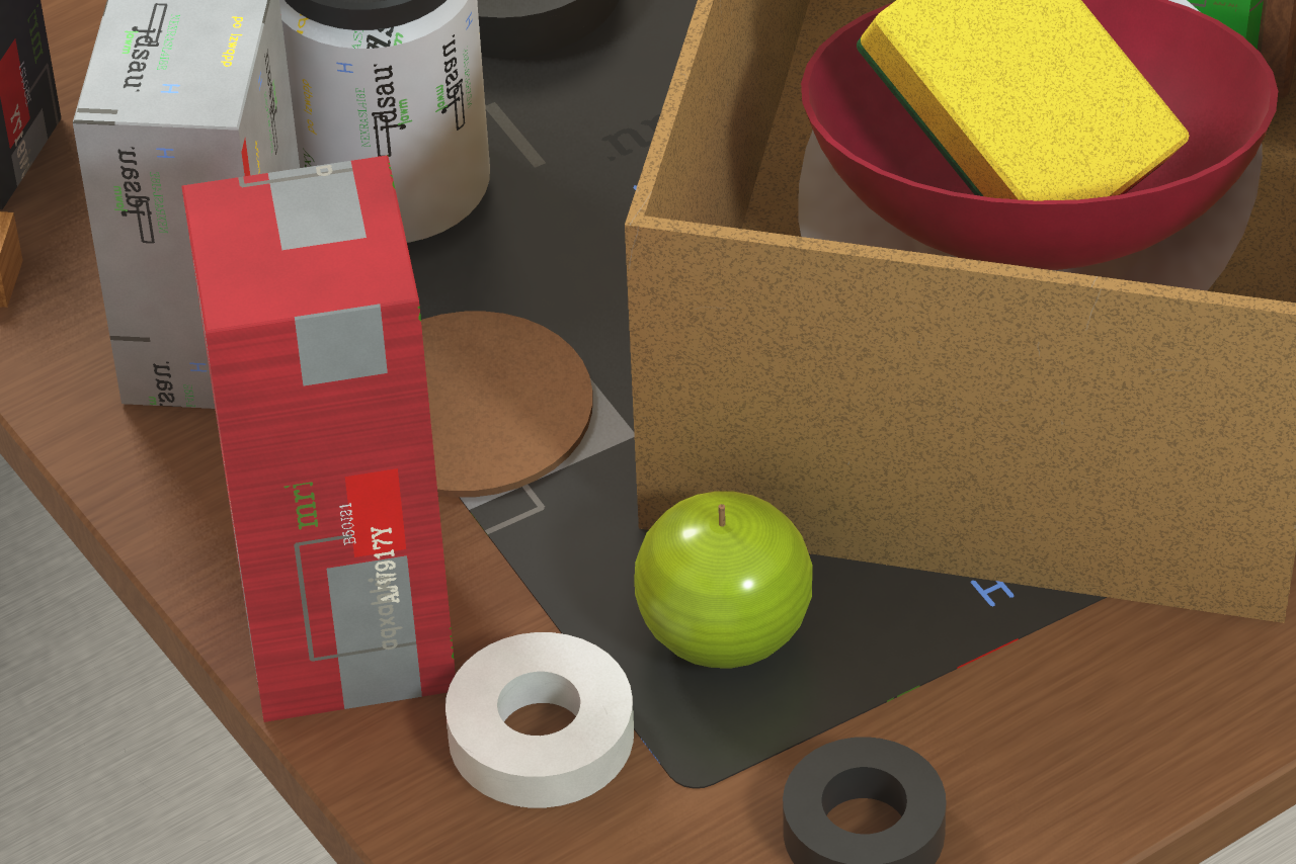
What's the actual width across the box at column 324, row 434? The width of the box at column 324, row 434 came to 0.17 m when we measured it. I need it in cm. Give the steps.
Actual span ≈ 17.0 cm, as given
So the width is 17.0 cm.
